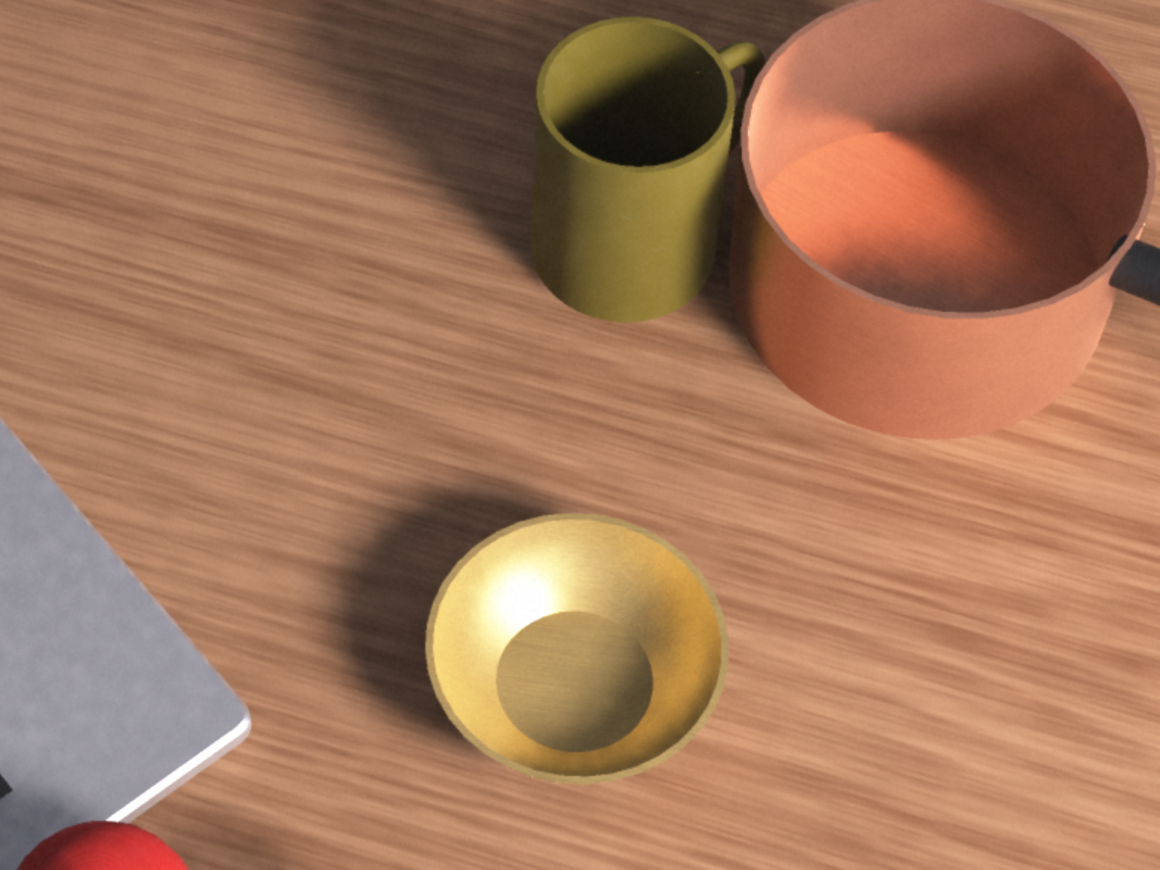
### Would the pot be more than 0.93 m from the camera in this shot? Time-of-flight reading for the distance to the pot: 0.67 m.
no

